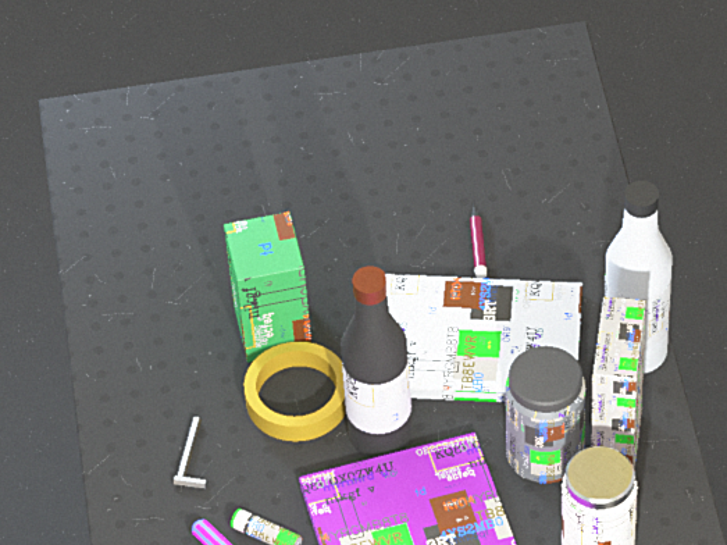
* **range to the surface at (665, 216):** 3.8 m
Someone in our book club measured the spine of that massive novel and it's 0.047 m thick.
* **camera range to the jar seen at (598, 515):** 2.7 m
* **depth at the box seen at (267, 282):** 2.9 m
